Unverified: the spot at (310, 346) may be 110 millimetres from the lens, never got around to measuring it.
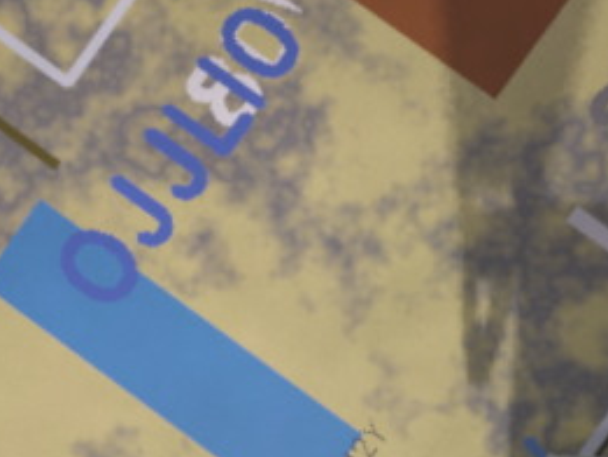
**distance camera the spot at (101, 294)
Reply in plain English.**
The distance from the camera to the spot at (101, 294) is 120 millimetres.

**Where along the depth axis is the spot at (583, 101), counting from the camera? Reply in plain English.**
The spot at (583, 101) sits 134 millimetres from the camera.

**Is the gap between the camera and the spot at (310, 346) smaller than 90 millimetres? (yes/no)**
No.

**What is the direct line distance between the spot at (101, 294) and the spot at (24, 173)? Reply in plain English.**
As the crow flies, the spot at (101, 294) to the spot at (24, 173) is 32 millimetres.

